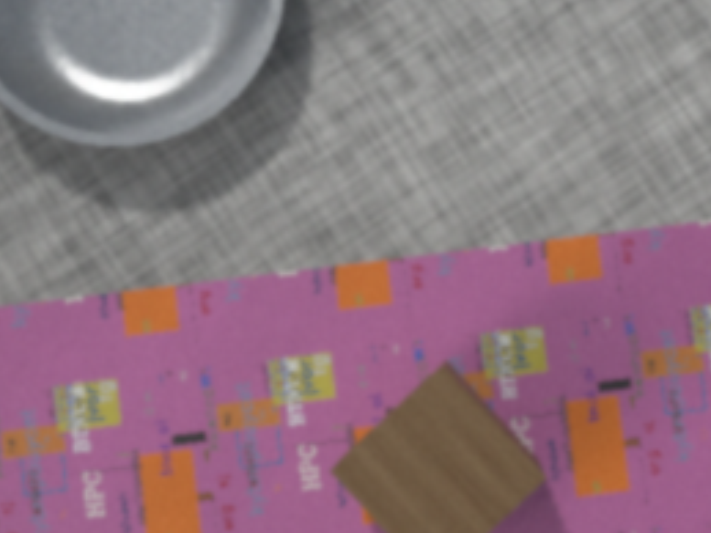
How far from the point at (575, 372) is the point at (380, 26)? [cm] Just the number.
10.5
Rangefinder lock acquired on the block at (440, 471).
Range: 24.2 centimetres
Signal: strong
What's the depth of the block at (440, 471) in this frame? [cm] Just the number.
24.2
